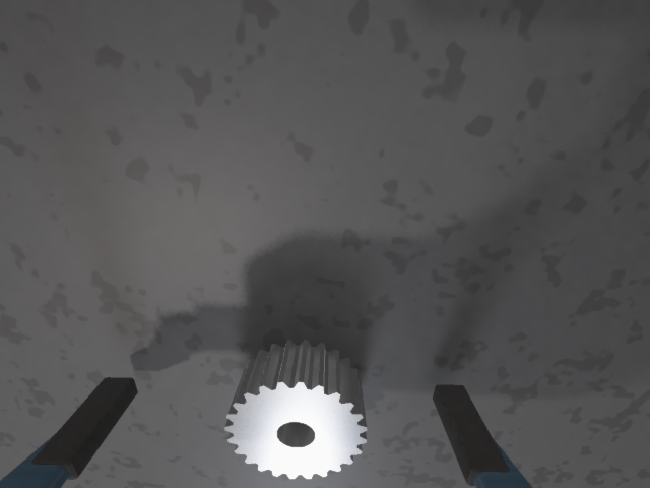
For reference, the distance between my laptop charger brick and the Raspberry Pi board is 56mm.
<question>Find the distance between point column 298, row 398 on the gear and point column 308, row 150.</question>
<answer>The Euclidean distance from point column 298, row 398 on the gear to point column 308, row 150 measures 71mm.</answer>
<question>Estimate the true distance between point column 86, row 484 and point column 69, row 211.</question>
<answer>The segment joining point column 86, row 484 and point column 69, row 211 has a length of 137mm.</answer>
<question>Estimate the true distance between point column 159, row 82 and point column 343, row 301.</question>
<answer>In the real scene, point column 159, row 82 and point column 343, row 301 are separated by 78mm, point to point.</answer>
